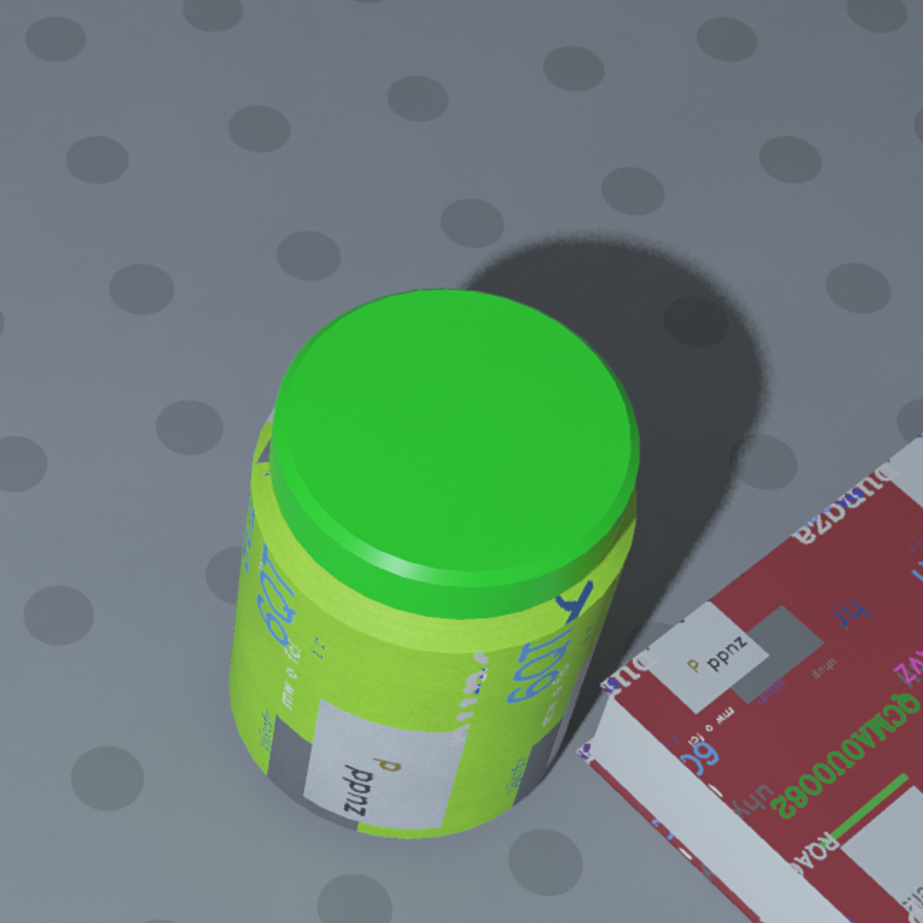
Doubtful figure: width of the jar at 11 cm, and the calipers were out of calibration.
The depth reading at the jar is 45 cm.
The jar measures 7 cm across.
